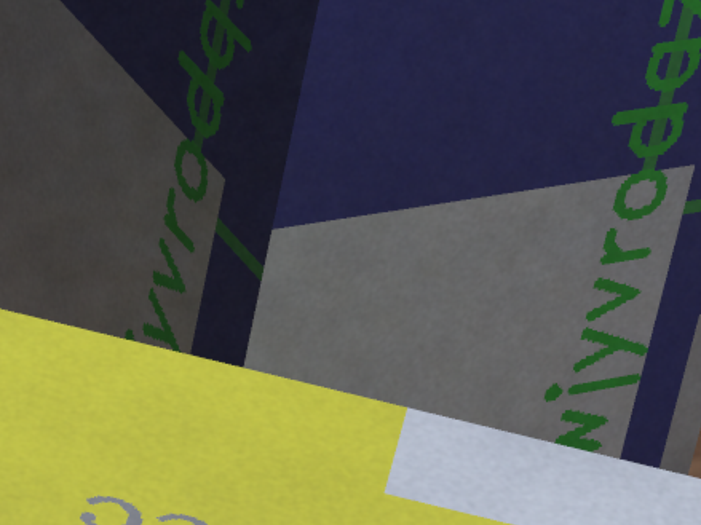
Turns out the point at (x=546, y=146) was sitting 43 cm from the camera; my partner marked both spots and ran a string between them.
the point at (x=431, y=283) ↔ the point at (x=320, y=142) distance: 2 cm.
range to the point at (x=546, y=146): 43 cm.
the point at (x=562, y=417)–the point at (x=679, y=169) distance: 3 cm.
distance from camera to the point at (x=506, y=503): 33 cm.
